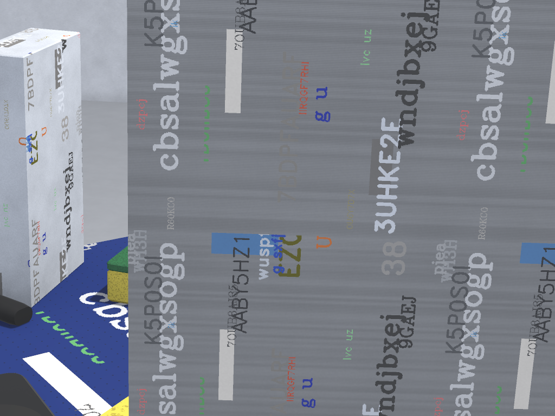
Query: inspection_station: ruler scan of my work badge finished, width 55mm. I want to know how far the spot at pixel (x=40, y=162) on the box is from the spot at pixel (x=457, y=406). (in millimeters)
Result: 441
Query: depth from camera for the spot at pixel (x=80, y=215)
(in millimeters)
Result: 890
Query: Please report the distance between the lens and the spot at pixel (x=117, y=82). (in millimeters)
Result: 4186
